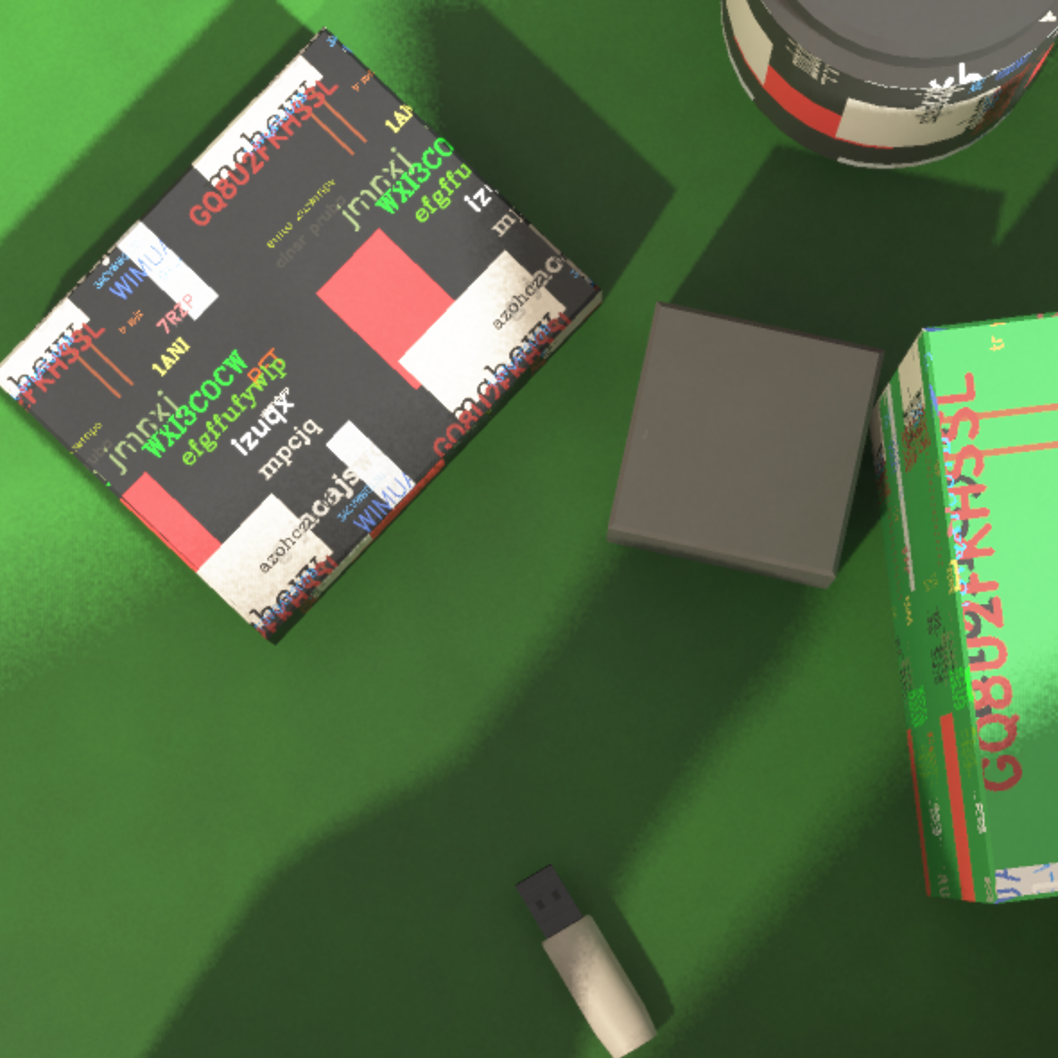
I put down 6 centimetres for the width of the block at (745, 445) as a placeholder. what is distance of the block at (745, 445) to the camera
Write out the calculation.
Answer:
True size ≈ 4.2 cm
Edge pixels: (632, 421), (858, 470)
Size in pixels = √((858 - 632)² + (470 - 421)²) = 231 px
Focal length ≈ 5160 px
Distance from the camera = focal length · true size / size in pixels = 5160 · 4.2 / 231 = 93.8 cm
